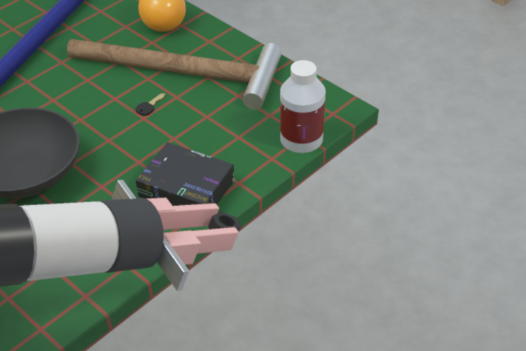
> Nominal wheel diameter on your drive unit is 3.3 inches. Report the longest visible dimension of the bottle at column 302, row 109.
The overall length of the bottle at column 302, row 109 works out to 4.5 inches.
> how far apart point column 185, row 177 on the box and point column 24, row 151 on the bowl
From point column 185, row 177 on the box to point column 24, row 151 on the bowl it is 8.6 inches.
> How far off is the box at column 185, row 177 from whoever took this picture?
The box at column 185, row 177 sits 38.1 inches from the camera.
